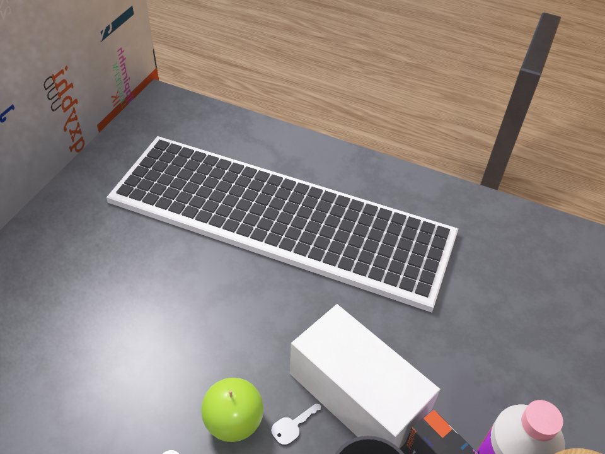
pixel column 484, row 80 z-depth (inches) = 91
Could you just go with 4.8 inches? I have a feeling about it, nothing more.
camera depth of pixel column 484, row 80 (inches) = 91
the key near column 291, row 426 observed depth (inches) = 25.5
